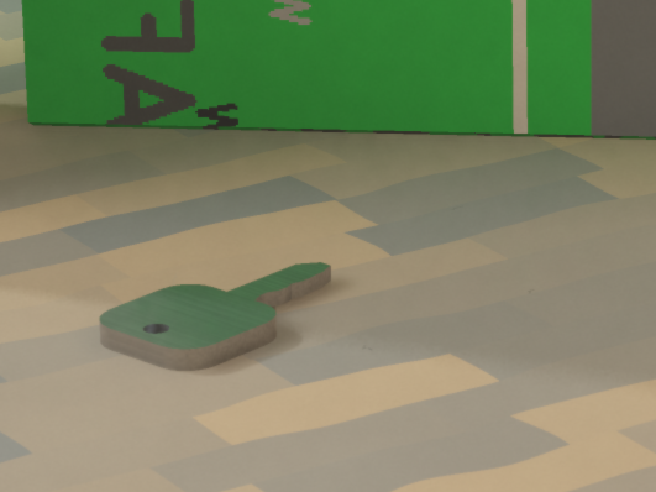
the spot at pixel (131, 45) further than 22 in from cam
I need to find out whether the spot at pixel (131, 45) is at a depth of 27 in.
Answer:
Yes.
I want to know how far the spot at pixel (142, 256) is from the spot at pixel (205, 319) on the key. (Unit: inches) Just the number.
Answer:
1.5
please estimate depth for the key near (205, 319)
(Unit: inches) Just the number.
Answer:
26.6
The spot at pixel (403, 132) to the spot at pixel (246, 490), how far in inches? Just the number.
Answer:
5.9
